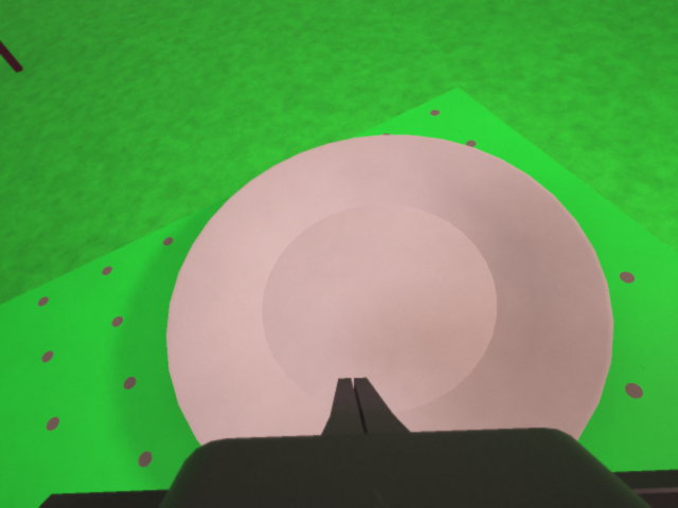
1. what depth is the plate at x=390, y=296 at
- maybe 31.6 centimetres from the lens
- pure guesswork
26.7 centimetres
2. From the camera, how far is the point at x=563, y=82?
162.2 centimetres
